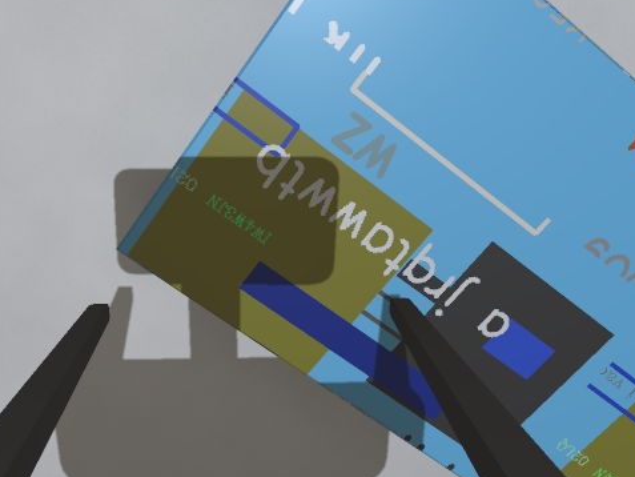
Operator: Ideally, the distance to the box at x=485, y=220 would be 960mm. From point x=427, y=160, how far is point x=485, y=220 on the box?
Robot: 23mm
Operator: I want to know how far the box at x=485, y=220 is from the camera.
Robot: 147mm
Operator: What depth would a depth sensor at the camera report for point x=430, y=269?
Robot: 150mm
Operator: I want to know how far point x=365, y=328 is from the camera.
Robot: 154mm
